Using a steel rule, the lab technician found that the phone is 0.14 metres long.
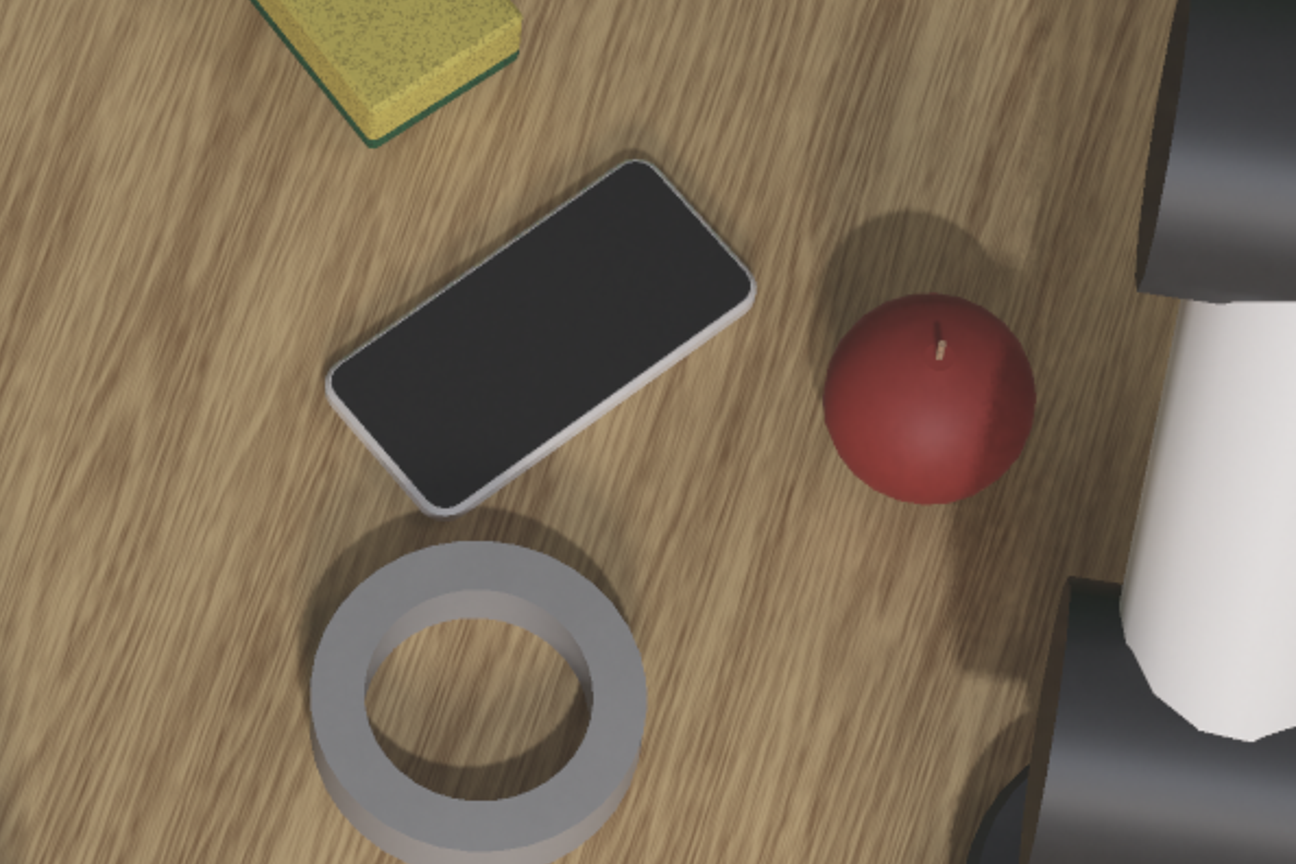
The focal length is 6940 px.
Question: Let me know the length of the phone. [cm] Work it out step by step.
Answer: Physical span ~ 14.0 cm (as stated)
There's nothing to calculate: the length is 14.0 cm.
